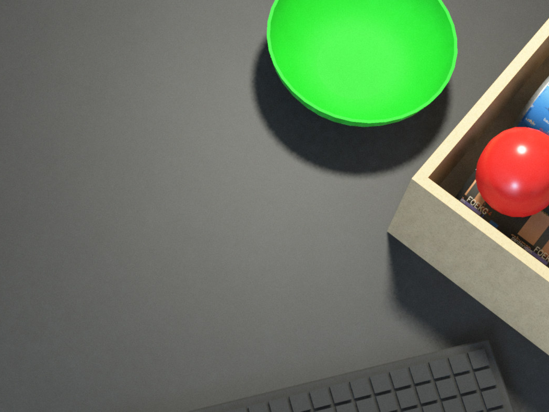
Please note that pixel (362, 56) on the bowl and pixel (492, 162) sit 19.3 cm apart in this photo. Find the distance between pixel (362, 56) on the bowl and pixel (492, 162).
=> 19.3 cm
